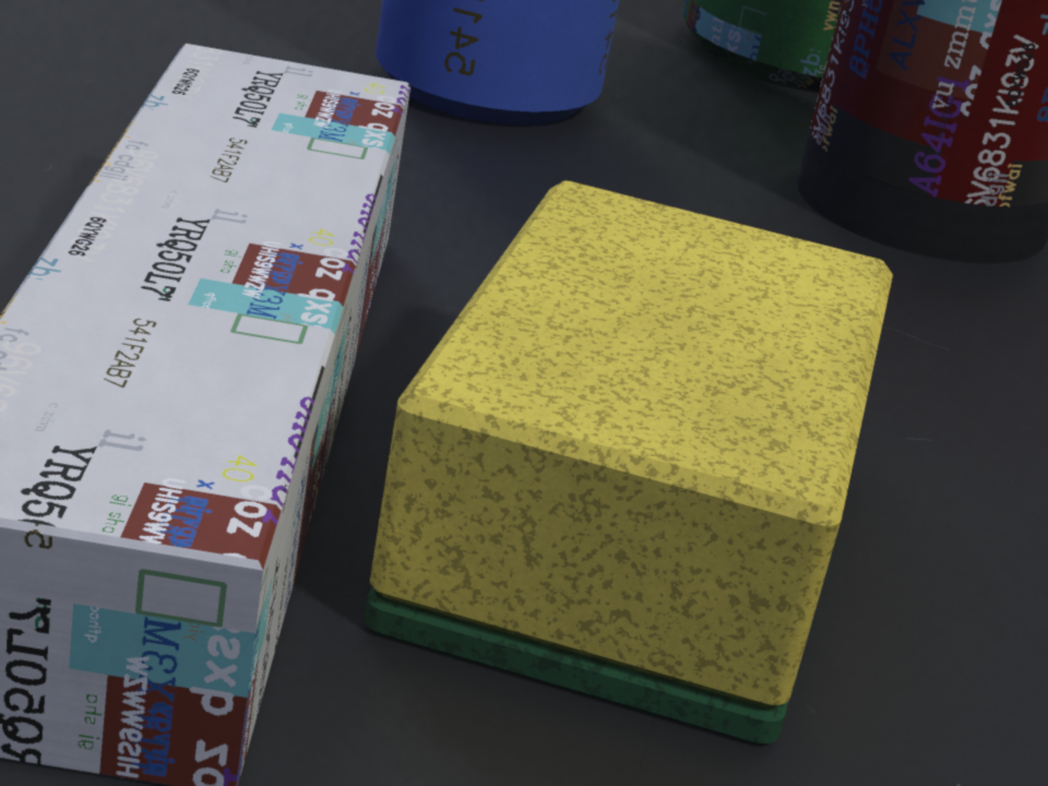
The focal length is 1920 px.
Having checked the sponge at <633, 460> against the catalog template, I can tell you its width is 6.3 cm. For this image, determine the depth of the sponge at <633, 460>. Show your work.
Real span ≈ 6.3 cm (given)
Edge pixels: (409, 385), (843, 509)
Span in the image = √((843 − 409)² + (509 − 385)²) = 451 px
Distance from the camera = focal length × real span / span in the image = 1920 × 6.3 / 451 = 26.8 cm
